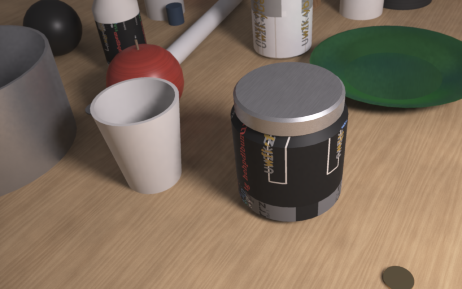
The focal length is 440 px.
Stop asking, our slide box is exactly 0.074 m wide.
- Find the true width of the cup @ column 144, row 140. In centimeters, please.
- Around 6.1 cm across.
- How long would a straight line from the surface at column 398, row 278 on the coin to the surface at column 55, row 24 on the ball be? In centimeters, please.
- roughly 49.1 cm
